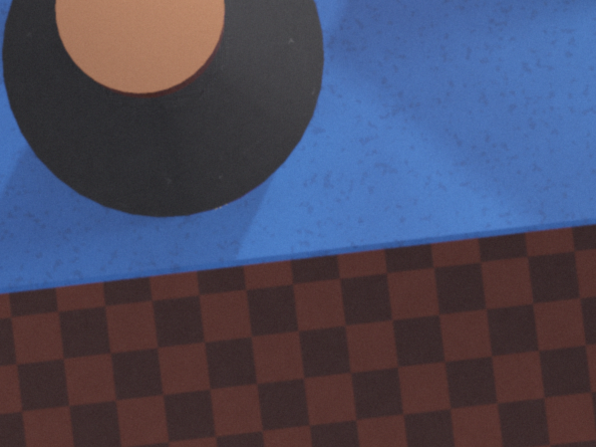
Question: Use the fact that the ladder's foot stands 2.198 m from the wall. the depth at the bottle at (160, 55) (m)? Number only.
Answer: 0.352

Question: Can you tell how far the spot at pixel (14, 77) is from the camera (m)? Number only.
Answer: 0.458

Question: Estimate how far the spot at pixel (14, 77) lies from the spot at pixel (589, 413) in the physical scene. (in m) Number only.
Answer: 1.071

